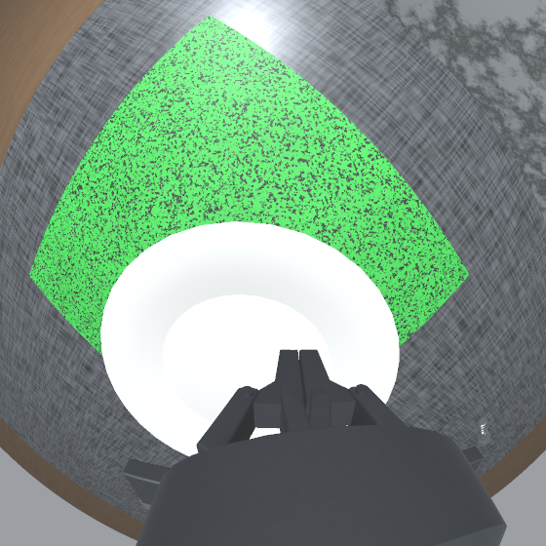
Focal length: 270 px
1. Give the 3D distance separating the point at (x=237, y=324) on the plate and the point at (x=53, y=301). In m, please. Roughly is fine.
roughly 0.18 m
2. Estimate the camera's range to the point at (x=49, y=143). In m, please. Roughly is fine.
roughly 0.15 m
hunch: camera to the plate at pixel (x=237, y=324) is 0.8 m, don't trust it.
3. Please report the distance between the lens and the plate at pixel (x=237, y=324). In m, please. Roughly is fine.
roughly 0.19 m
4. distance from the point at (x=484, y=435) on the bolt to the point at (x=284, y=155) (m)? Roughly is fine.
roughly 0.4 m
